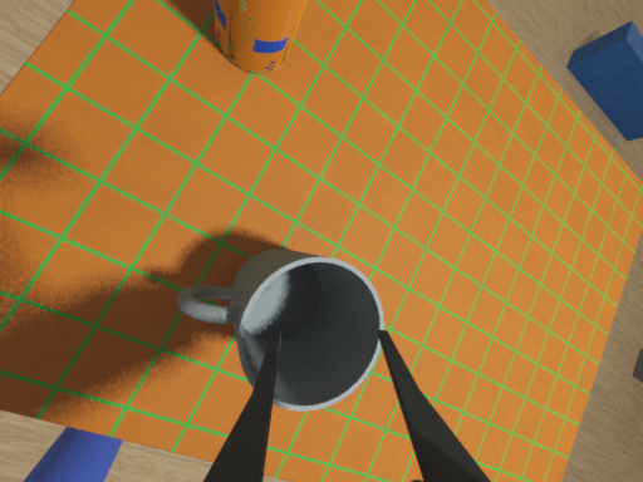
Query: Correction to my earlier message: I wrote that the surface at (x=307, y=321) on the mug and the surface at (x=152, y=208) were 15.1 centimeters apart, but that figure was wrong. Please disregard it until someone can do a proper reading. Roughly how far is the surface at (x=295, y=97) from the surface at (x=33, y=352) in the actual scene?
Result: Around 30.1 centimeters, point to point.
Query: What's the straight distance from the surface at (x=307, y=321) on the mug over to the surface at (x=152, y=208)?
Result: I get 17.2 centimeters.
